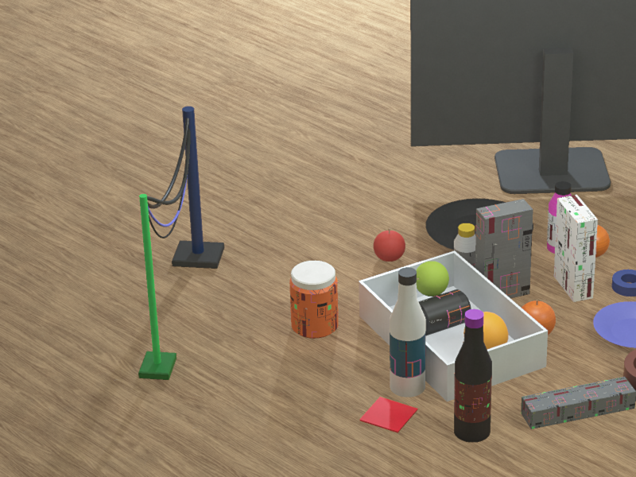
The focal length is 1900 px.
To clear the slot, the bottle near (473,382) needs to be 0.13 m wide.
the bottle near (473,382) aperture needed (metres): 0.06
